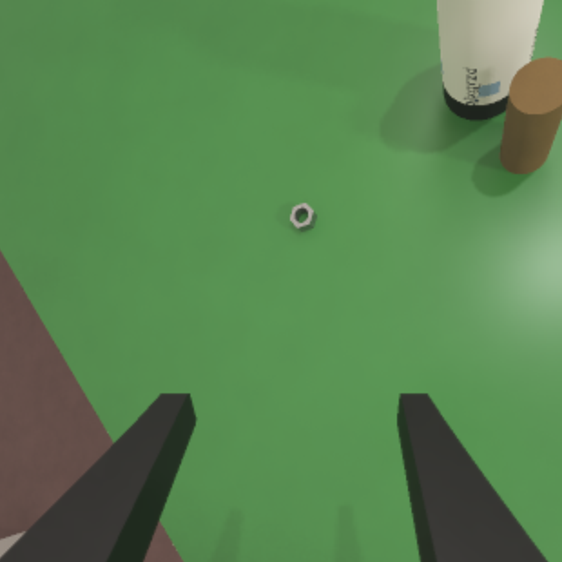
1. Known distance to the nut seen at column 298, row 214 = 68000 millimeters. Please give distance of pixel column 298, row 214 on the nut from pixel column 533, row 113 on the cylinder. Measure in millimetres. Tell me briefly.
I get 155 millimeters.
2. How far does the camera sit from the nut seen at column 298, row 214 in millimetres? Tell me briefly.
Roughly 307 millimeters. The 68000 millimeters figure must have the wrong number or unit.
